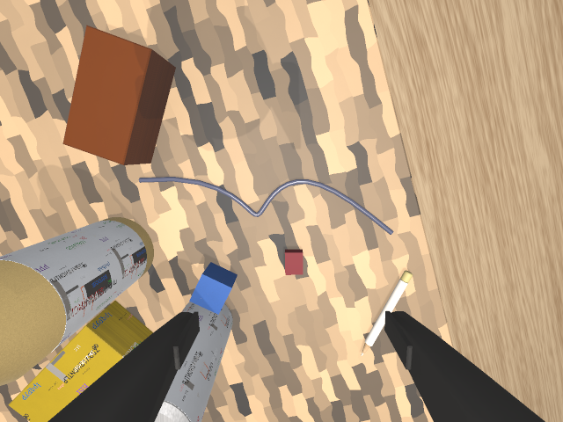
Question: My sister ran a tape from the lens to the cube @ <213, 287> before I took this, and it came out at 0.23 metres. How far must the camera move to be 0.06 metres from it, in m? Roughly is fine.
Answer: 0.17

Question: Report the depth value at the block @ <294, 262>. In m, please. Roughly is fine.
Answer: 0.24

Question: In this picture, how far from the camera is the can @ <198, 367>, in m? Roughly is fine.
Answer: 0.18

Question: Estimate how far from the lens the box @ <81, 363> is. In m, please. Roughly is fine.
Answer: 0.23

